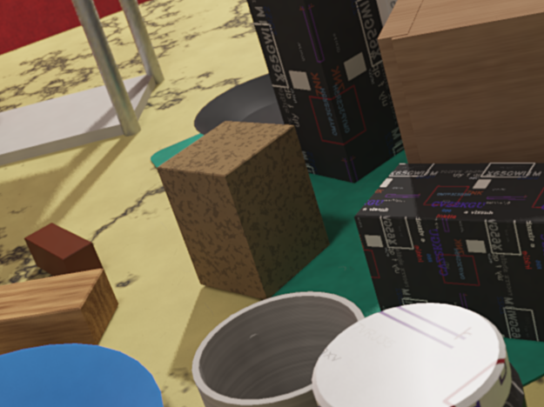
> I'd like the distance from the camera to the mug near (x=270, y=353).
18.1 inches
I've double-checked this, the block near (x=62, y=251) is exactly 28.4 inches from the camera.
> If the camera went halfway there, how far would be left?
14.2 inches
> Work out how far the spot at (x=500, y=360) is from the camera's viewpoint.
12.3 inches
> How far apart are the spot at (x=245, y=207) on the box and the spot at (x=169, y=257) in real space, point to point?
5.7 inches
